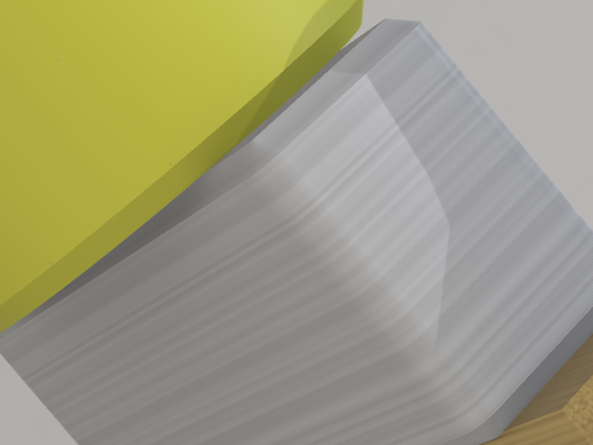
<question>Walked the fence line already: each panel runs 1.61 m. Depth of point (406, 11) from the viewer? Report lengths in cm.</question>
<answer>300.7 centimetres</answer>
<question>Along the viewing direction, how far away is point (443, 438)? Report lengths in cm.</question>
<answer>27.2 centimetres</answer>
